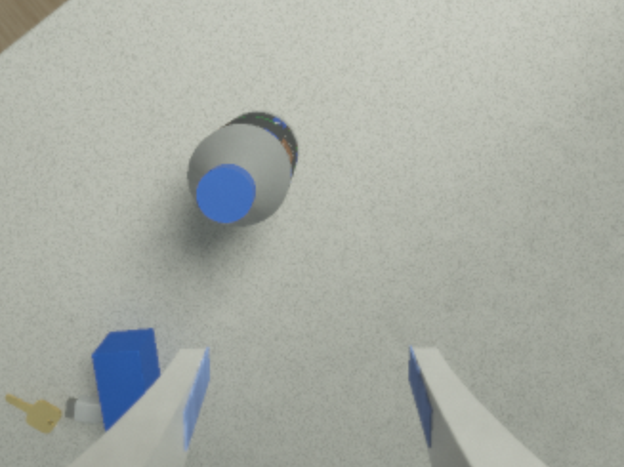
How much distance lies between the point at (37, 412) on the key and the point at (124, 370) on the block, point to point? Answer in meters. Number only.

0.11

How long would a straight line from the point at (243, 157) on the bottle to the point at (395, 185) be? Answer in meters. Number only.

0.17

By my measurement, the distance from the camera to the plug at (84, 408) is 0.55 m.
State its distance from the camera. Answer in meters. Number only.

0.55

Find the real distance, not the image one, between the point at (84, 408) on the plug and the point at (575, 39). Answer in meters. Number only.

0.52

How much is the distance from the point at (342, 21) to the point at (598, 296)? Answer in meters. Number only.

0.32

